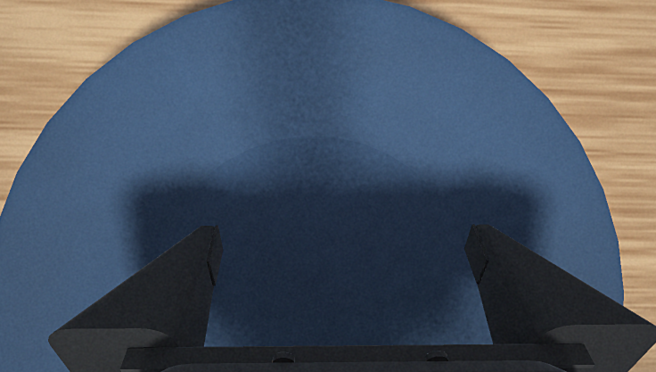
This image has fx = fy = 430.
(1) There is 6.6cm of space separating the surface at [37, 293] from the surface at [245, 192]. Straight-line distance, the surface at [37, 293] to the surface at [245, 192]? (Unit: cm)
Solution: 6.6cm
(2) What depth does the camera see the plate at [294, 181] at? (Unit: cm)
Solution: 13.9cm
